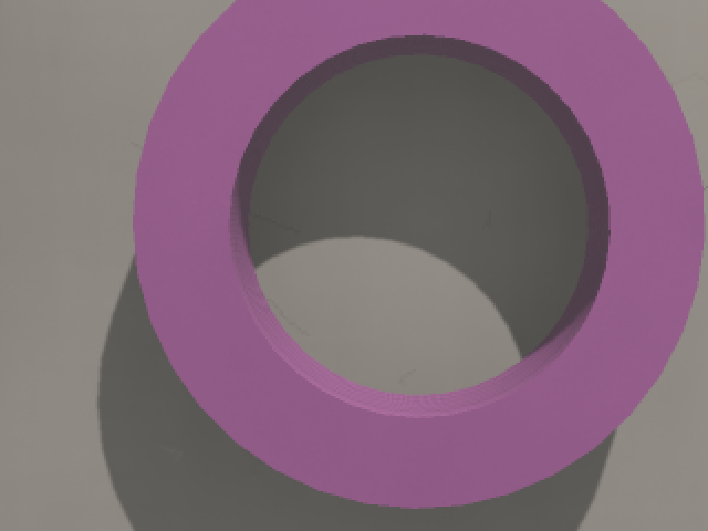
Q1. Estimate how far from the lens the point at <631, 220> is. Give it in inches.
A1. 7.6

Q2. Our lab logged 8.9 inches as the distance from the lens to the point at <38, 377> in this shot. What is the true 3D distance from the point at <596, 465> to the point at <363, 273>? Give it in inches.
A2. 2.7

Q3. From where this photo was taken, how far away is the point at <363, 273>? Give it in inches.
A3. 8.7

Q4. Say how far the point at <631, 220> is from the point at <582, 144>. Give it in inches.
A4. 0.8

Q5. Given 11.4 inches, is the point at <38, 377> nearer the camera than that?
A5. yes

